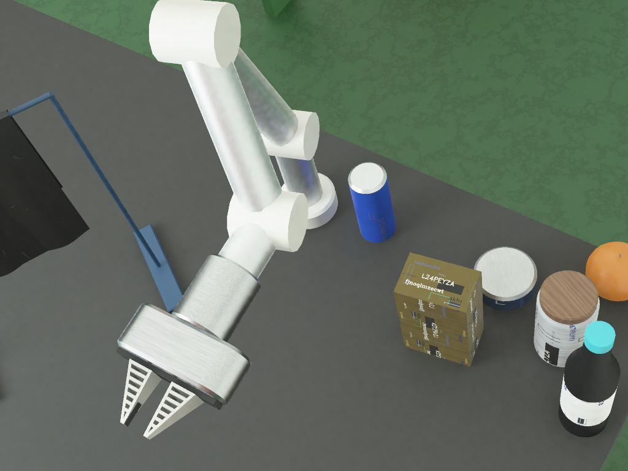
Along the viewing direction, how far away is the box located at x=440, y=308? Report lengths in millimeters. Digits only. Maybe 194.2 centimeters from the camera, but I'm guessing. 1068
